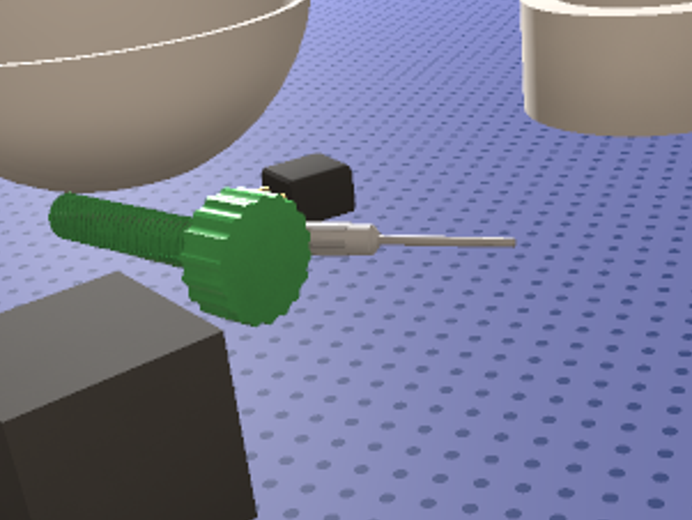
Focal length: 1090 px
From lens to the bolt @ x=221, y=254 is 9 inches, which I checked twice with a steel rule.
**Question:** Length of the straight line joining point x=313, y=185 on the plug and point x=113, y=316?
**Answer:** I get 4.9 inches.

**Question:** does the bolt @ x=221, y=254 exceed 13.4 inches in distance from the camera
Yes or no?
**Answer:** no

